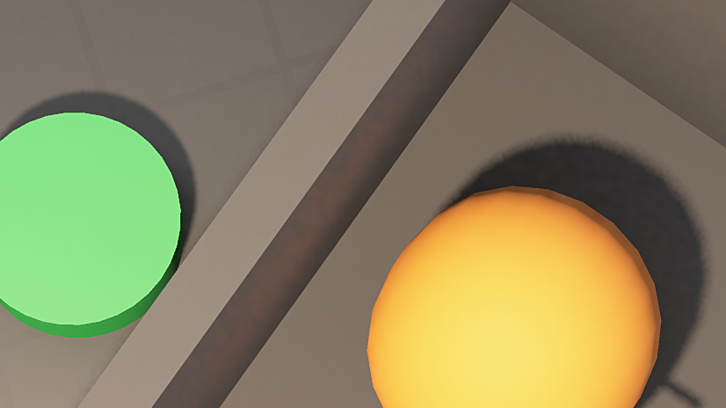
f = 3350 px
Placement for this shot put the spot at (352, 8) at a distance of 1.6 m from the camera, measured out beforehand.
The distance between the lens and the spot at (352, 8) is 1.6 m.
